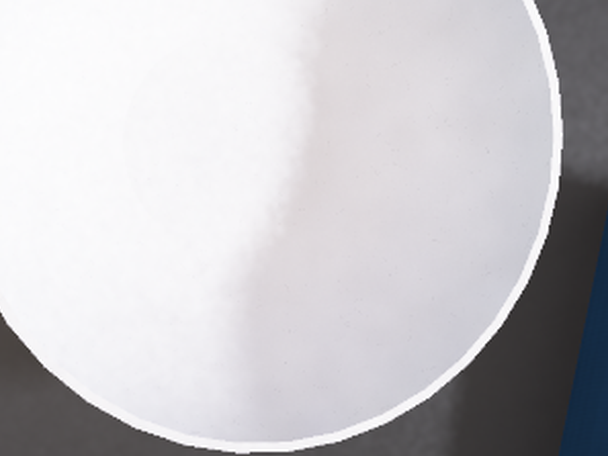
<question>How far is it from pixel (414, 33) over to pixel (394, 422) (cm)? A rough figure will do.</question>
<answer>~14 cm.</answer>
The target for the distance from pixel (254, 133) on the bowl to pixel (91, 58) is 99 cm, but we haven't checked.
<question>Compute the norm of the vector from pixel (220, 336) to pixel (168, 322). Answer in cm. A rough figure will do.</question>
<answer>~2 cm.</answer>
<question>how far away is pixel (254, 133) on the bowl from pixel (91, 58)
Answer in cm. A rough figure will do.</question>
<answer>~6 cm.</answer>
